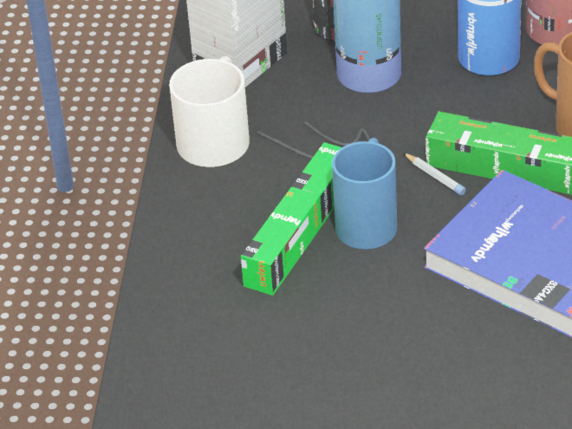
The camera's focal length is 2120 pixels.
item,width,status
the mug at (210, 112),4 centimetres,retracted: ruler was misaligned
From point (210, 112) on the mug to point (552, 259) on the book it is 41 centimetres.
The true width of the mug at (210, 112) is 8 centimetres.
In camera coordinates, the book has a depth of 220 centimetres.
